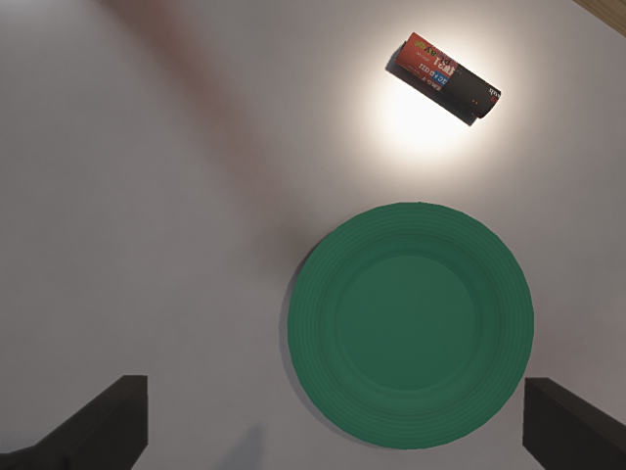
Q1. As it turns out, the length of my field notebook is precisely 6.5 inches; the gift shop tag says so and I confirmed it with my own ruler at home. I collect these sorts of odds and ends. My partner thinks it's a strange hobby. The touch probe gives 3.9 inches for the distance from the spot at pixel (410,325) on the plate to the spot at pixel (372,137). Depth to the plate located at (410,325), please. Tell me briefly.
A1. 8.9 inches from the camera.

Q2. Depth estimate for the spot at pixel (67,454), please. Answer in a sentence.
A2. It's 2.2 inches away.

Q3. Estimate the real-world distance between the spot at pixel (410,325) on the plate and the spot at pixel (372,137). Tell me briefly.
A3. According to the information above, 3.9 inches.

